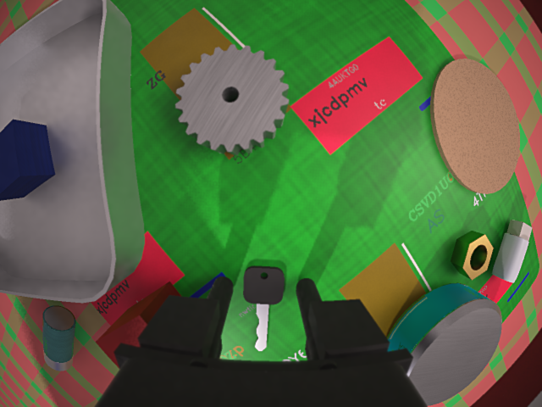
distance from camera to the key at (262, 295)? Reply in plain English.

Depth: 0.13 m.

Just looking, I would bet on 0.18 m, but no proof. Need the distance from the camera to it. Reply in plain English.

0.13 m from the camera.

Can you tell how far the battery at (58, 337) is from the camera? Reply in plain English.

The battery at (58, 337) sits about 0.113 m away.

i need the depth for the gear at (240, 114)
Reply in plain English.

About 0.103 m.

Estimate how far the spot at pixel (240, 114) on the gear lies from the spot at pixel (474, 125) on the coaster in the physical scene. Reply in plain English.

approx 0.142 m

